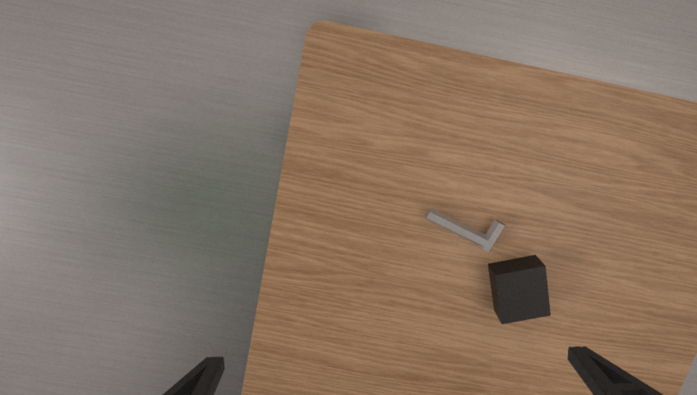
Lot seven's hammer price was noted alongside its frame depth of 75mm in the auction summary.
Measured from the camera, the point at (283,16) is 313mm away.
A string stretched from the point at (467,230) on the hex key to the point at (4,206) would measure 299mm.
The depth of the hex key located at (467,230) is 342mm.
